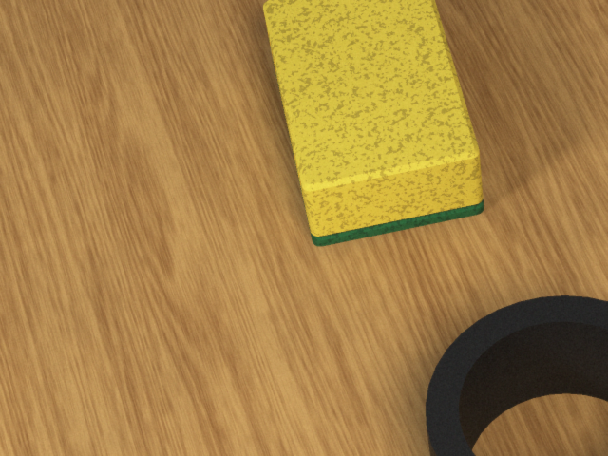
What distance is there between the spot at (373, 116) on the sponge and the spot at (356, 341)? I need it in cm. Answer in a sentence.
They're about 9.6 centimetres apart.
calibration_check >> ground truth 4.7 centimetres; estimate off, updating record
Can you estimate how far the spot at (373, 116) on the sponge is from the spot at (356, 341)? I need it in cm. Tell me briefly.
4.7 centimetres
